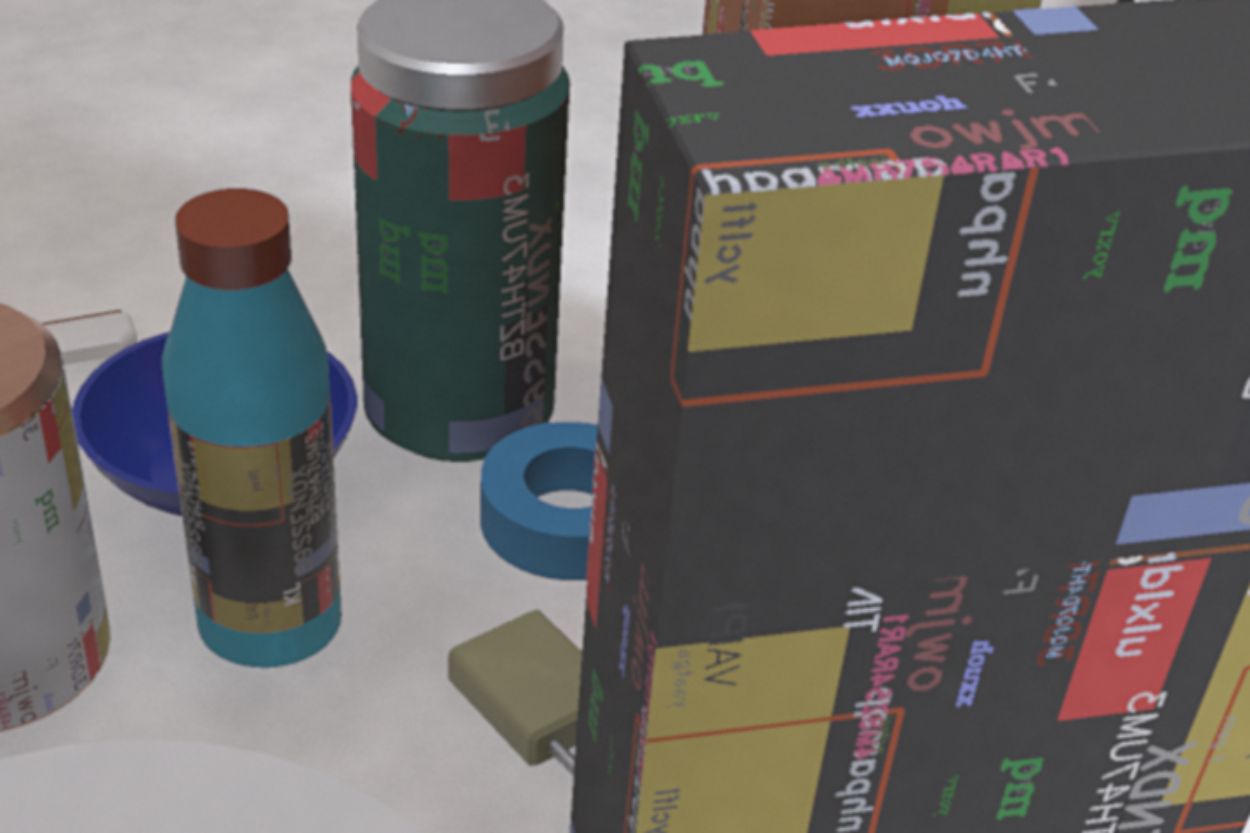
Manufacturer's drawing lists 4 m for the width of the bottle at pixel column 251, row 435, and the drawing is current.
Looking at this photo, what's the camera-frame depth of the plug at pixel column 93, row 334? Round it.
66 cm

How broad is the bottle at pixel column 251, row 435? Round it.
It looks closer to 4 cm, so I'd double-check that 4 m.

